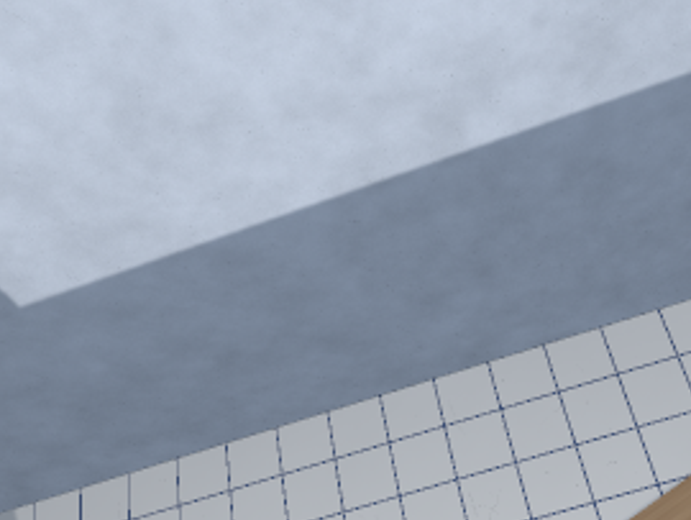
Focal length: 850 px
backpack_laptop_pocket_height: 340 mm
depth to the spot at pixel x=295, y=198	671 mm
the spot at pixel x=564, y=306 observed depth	843 mm
